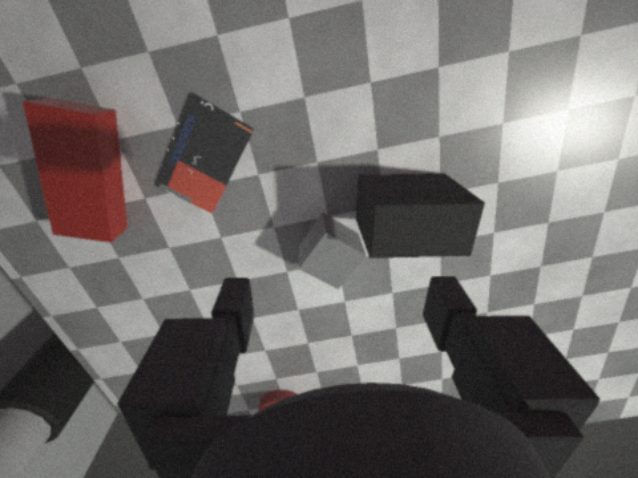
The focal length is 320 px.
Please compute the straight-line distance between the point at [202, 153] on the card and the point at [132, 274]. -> 14.9 centimeters.
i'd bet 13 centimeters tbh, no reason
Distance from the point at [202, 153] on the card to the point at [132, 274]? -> 14.9 centimeters.
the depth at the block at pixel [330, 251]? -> 26.3 centimeters.
